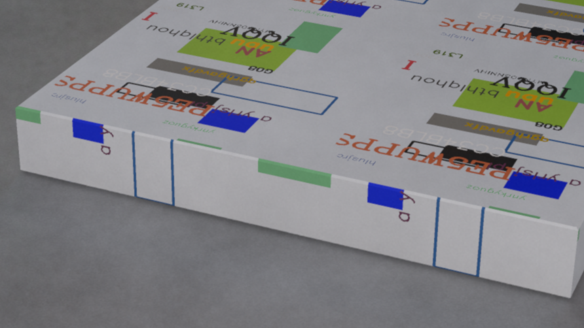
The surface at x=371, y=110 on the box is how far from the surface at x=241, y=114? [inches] 1.9 inches
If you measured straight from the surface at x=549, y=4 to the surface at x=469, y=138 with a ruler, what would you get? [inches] 5.4 inches
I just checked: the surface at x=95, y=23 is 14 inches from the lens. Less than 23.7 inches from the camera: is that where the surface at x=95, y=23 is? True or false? true
